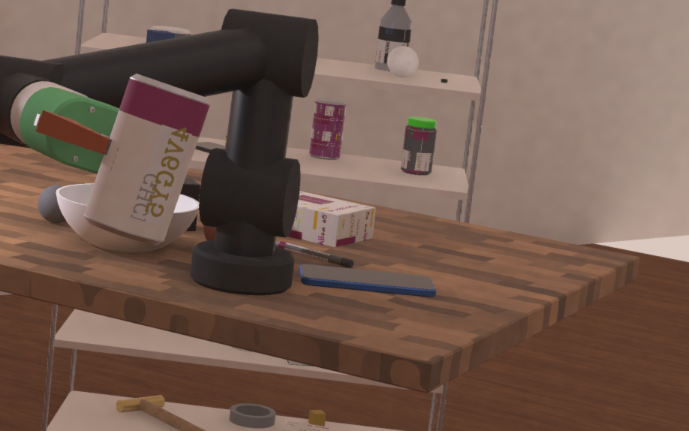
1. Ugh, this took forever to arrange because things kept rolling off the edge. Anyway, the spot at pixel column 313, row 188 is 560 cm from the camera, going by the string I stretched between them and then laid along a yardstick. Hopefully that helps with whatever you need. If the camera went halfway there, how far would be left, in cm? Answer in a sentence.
Going by the figure you gave, it's 280 cm.
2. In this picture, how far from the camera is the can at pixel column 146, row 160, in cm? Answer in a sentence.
The depth is 141 cm.
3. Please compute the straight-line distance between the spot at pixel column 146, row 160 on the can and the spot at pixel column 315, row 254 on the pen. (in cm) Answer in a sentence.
I get 65 cm.
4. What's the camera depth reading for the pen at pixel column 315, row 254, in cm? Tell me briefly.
Depth: 204 cm.
